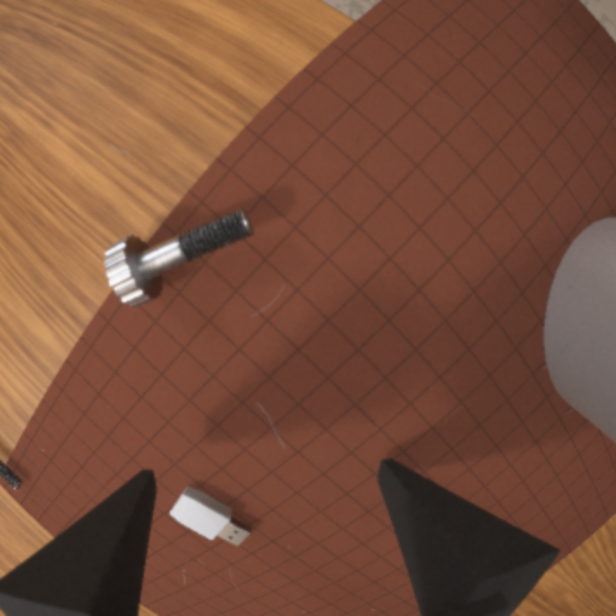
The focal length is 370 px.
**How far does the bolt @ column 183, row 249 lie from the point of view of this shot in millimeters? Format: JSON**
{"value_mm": 110}

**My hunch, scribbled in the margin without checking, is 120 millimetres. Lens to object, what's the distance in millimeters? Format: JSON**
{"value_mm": 110}

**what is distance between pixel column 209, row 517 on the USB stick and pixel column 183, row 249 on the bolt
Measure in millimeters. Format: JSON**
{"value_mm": 115}

